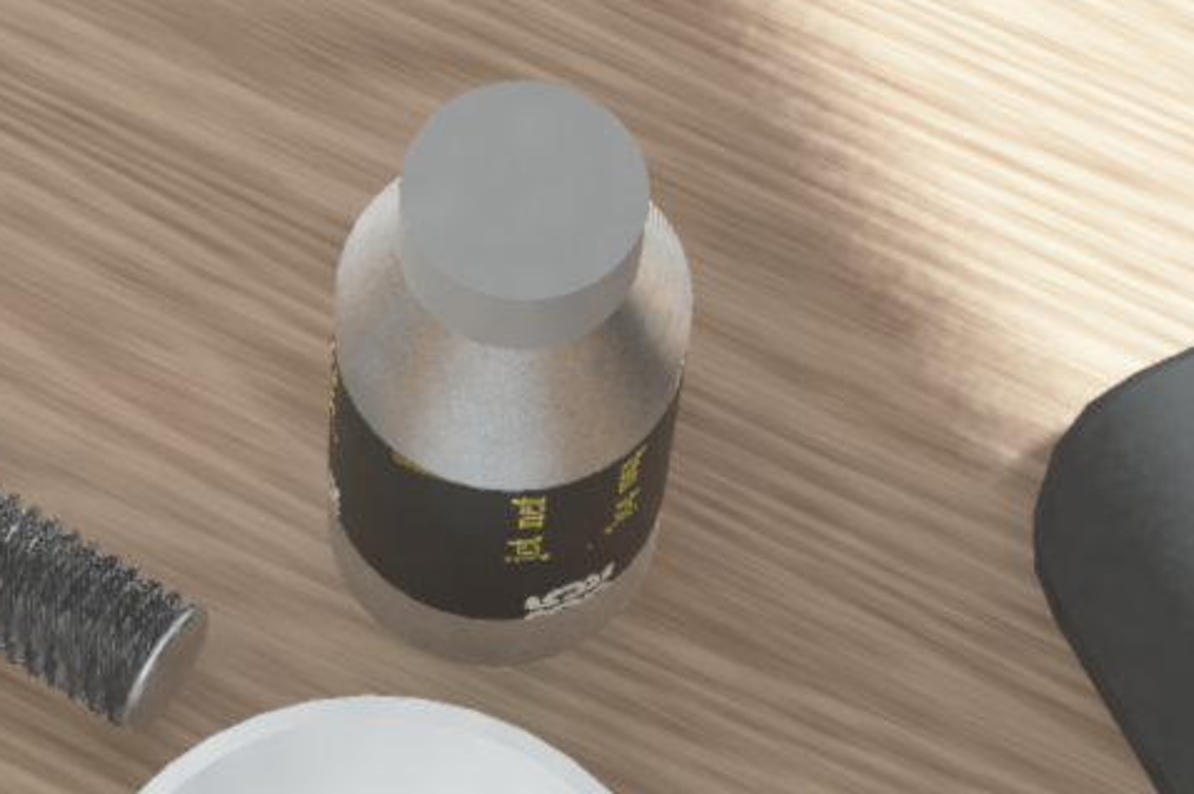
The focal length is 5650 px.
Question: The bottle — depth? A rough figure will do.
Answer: 69 centimetres from the camera.

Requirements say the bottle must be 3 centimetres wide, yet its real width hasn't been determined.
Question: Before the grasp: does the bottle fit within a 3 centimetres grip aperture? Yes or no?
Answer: no

